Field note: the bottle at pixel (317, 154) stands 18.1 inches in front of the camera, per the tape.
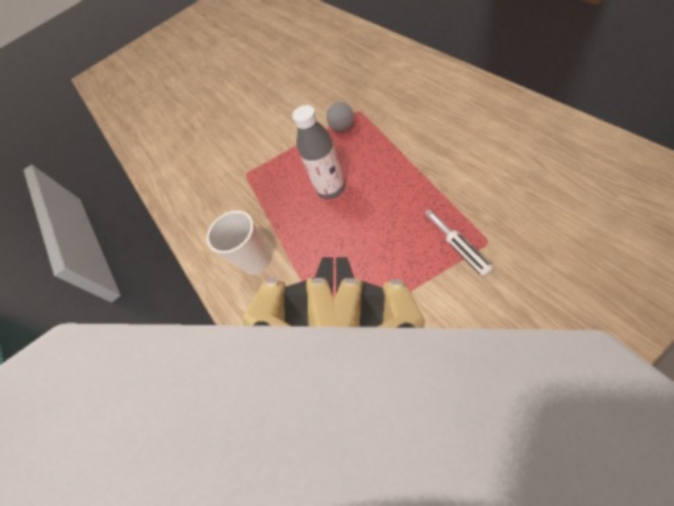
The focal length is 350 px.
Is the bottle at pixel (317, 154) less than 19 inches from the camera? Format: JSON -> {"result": true}
